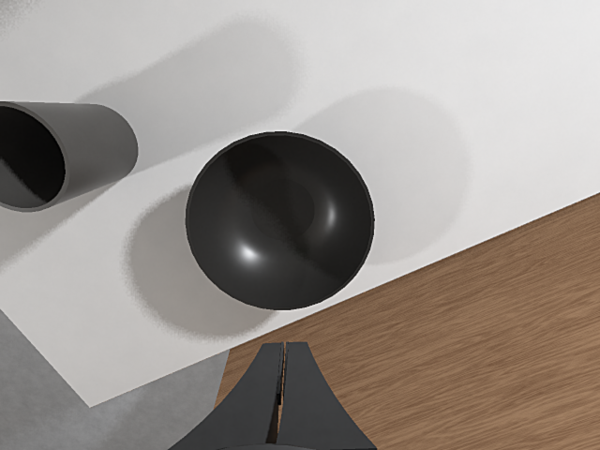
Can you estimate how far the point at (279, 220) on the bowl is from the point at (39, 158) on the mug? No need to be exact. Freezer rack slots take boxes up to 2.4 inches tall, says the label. Around 9 inches.
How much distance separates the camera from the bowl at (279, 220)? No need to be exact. Around 14 inches.
